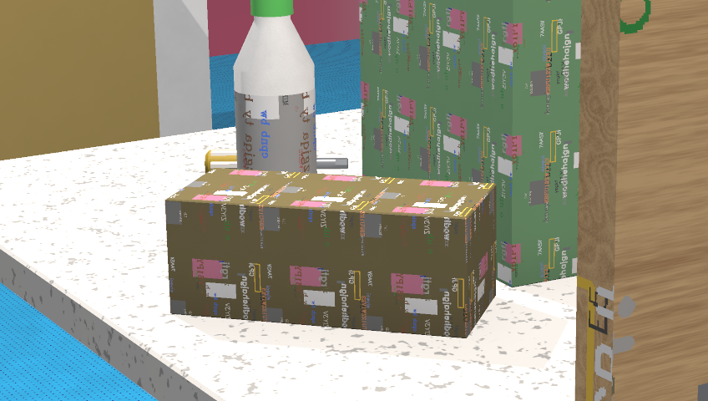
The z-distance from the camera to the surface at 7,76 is 3.901 metres.
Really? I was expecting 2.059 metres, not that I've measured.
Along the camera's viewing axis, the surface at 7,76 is 3.901 metres out.
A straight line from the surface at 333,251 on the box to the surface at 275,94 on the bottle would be 0.219 metres long.
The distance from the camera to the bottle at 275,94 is 1.165 metres.
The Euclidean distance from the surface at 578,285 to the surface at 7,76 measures 3.451 metres.
